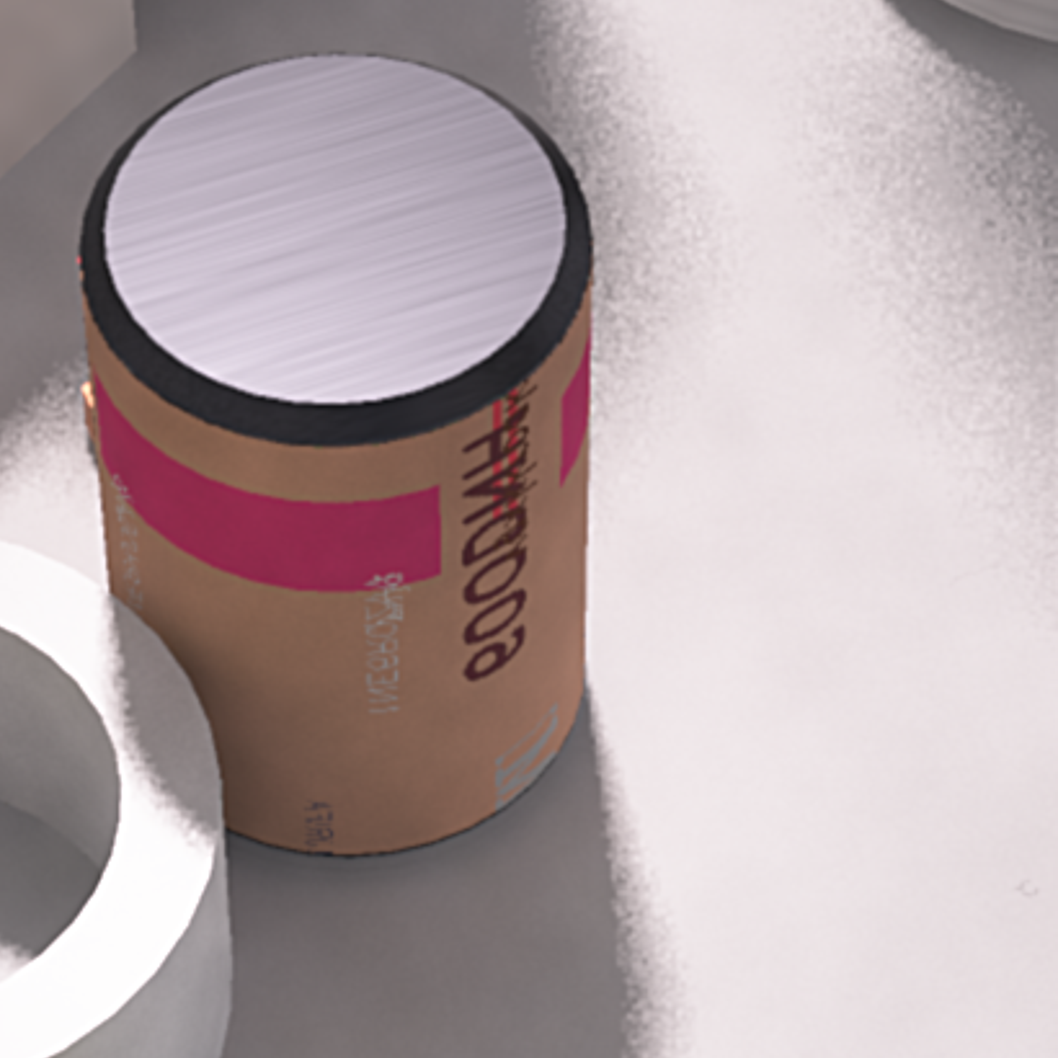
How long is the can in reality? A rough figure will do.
Approximately 13 cm

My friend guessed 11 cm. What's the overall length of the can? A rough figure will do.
Approximately 13 cm

